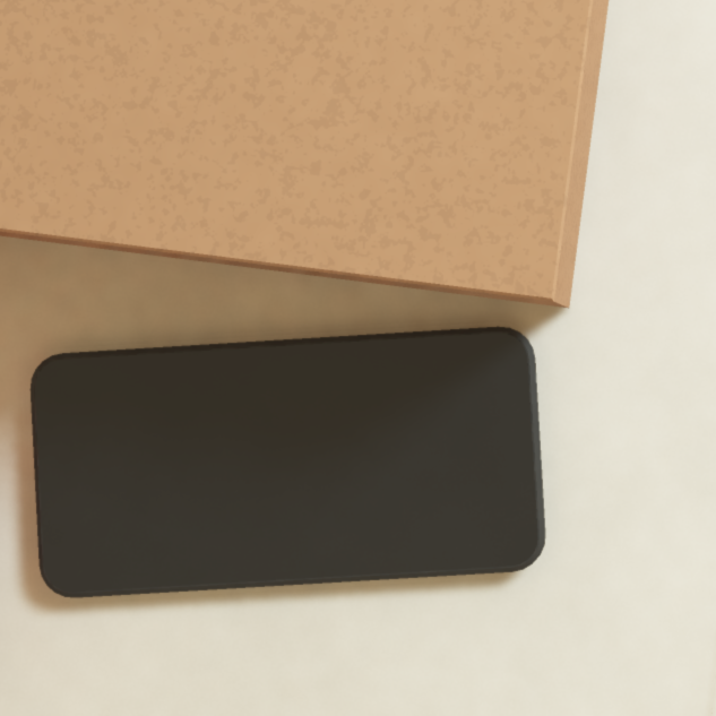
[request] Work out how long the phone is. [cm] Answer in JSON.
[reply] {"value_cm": 15.6}
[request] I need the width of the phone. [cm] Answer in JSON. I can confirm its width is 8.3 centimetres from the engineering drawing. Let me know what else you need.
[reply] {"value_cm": 8.3}
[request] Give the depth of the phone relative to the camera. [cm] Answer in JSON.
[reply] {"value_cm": 87.1}
